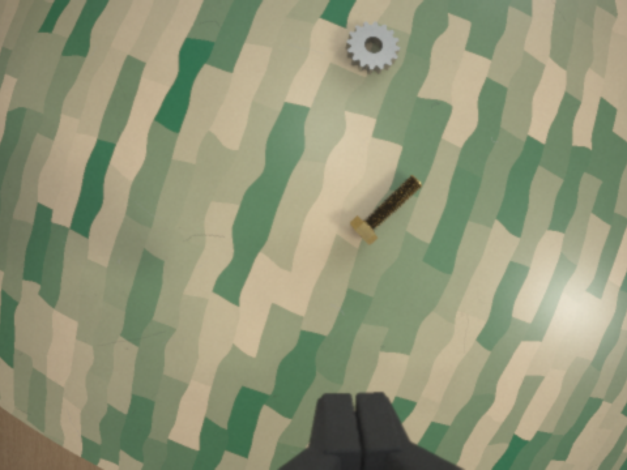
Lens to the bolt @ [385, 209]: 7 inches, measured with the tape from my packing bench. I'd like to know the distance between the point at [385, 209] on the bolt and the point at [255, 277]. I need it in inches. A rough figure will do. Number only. 3
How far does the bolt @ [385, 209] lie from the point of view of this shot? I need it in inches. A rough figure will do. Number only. 7
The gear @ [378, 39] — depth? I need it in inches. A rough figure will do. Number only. 7
